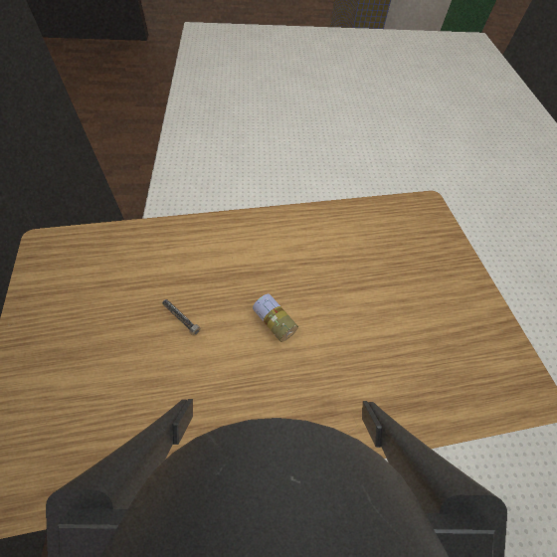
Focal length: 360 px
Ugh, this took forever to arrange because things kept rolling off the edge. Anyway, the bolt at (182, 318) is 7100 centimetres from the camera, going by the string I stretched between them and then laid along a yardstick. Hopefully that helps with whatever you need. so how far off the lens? That 7100 centimetres doesn't fit this picture. I'd estimate 40 centimetres.
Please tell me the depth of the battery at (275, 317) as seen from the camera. 39 centimetres
